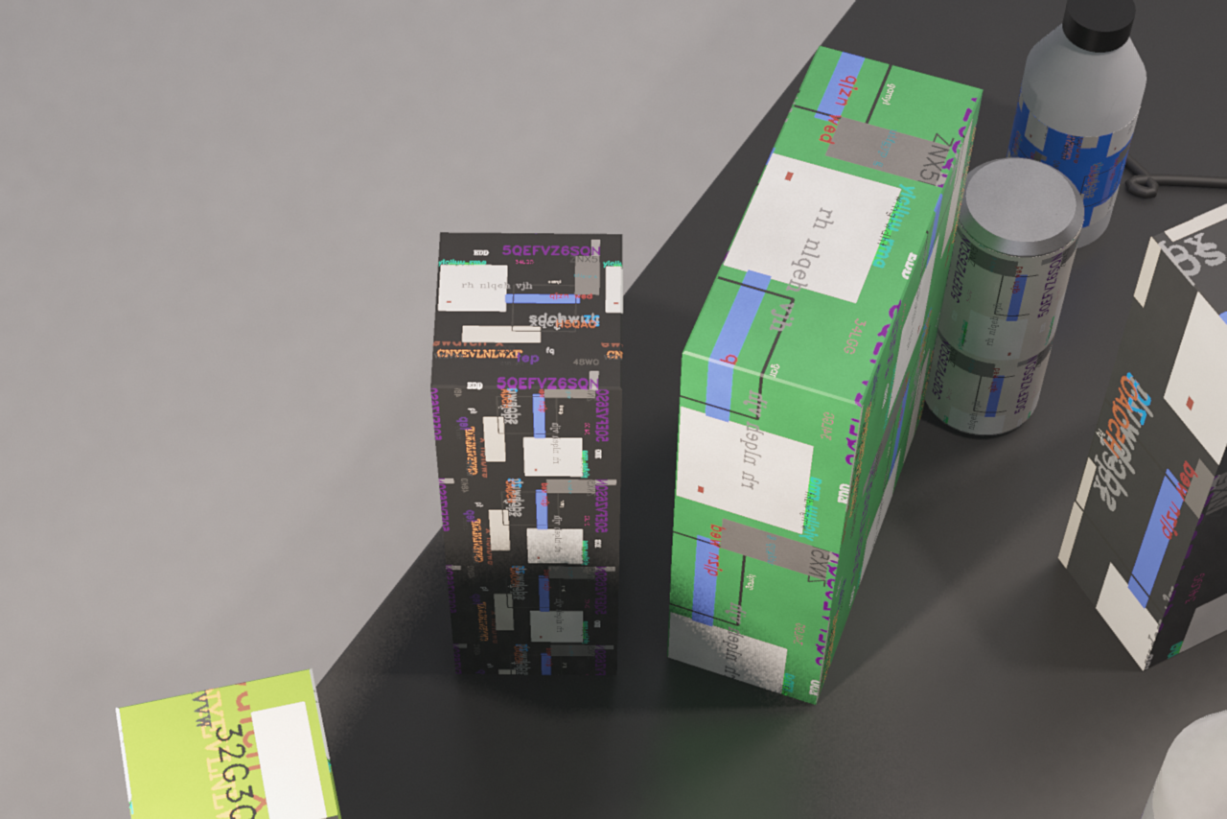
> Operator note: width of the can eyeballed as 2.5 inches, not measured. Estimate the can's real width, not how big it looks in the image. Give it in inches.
1.9 inches.
